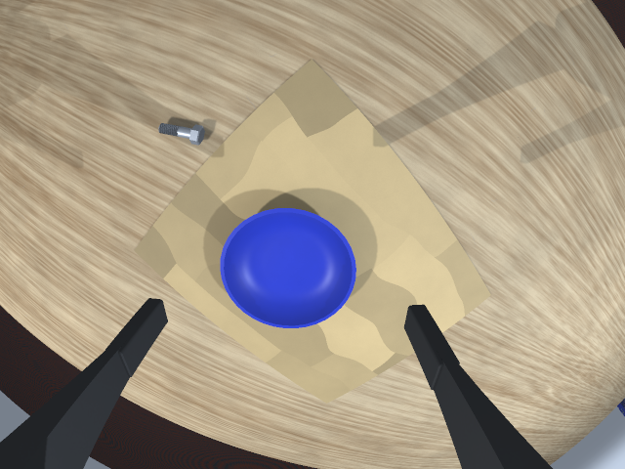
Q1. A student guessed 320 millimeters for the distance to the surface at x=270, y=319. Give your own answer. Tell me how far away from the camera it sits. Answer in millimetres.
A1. 233 millimeters

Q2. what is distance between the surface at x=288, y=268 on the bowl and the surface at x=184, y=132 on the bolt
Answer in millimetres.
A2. 130 millimeters

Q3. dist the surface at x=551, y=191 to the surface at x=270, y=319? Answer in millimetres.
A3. 280 millimeters

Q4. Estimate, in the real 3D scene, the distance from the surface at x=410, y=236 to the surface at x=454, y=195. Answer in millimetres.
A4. 49 millimeters

